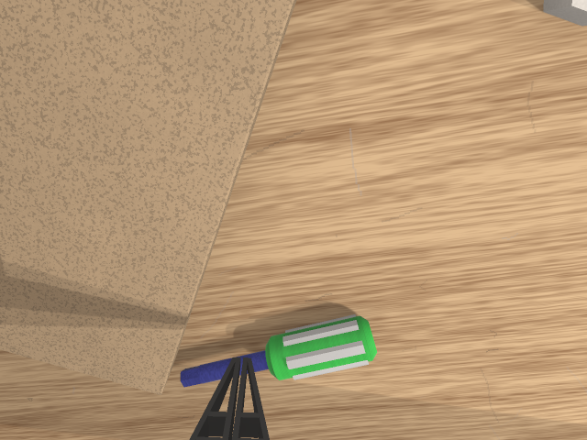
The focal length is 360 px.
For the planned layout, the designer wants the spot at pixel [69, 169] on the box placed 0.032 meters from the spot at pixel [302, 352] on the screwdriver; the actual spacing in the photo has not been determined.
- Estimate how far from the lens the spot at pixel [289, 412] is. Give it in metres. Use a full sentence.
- The depth of the spot at pixel [289, 412] is 0.2 meters.
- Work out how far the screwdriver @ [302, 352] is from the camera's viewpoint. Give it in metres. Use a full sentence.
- The distance from the camera to the screwdriver @ [302, 352] is 0.159 meters.
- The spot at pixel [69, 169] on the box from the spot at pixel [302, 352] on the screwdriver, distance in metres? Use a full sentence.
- The vector from the spot at pixel [69, 169] on the box to the spot at pixel [302, 352] on the screwdriver has a length of 0.119 meters.
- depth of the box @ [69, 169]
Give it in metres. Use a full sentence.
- The box @ [69, 169] has a depth from the camera of 0.123 meters.
